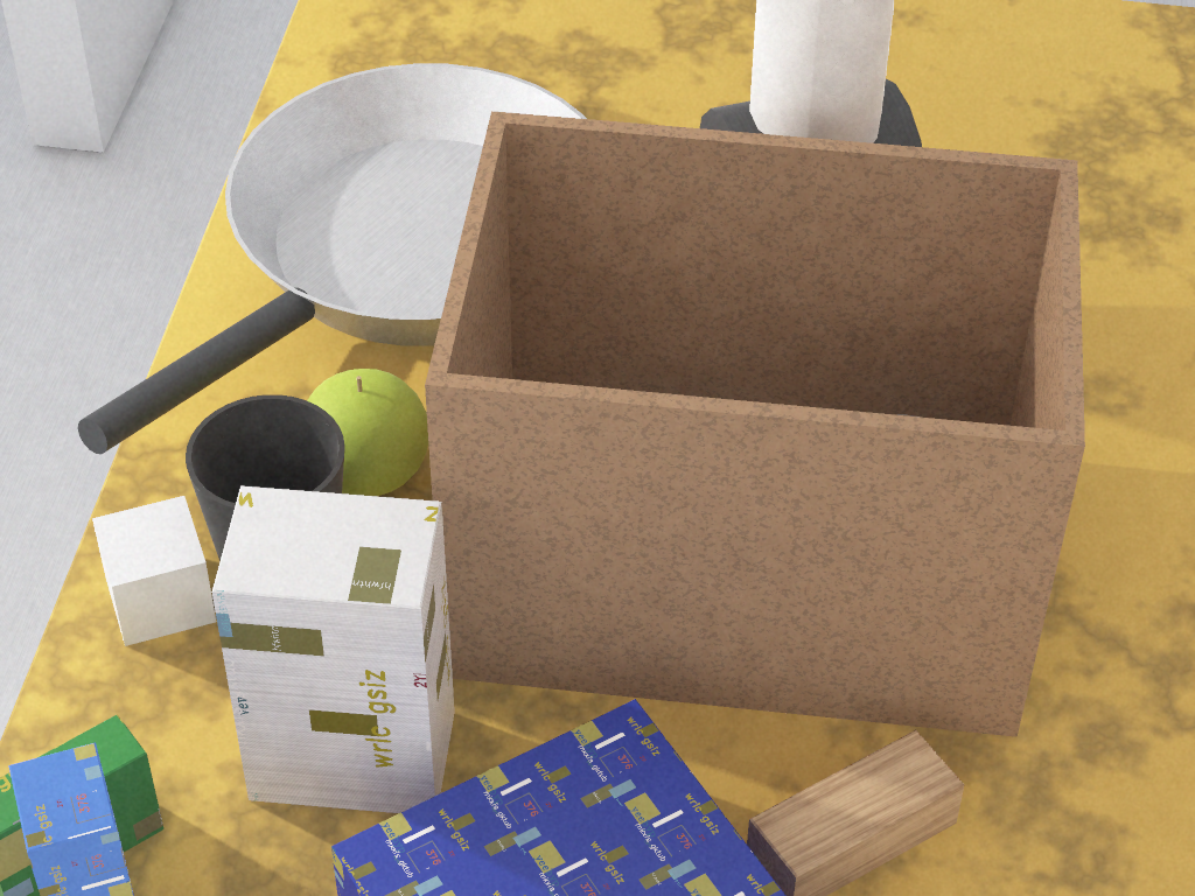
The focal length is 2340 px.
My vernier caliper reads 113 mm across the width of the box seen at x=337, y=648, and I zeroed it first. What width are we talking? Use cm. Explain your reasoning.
Real size = 11.3 cm (your figure)
There's nothing to calculate: the width is 11.3 cm.
